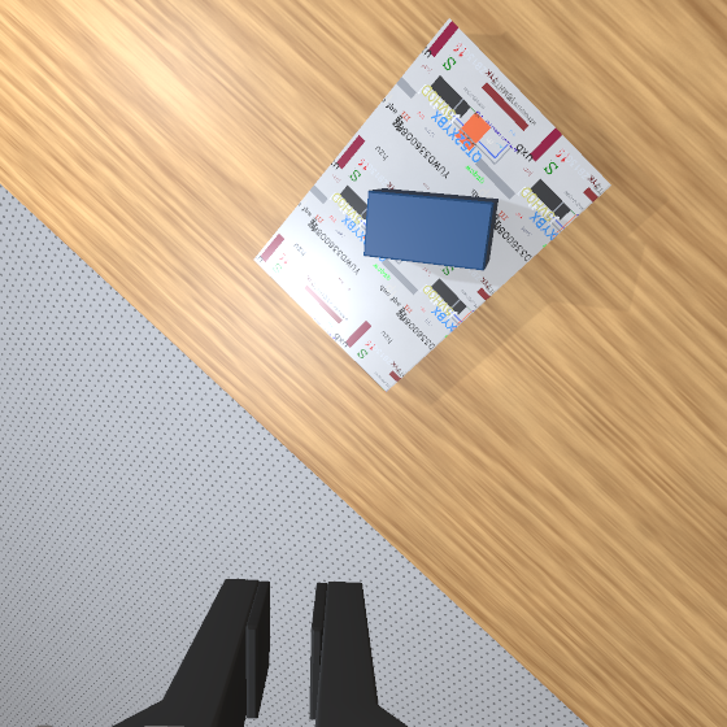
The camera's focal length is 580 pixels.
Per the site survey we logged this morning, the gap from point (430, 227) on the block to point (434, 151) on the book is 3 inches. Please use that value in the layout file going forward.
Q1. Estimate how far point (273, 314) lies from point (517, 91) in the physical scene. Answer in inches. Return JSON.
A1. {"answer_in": 12}

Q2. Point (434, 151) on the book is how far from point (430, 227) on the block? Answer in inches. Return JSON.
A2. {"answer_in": 3}

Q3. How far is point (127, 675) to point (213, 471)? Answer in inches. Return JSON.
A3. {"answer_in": 45}

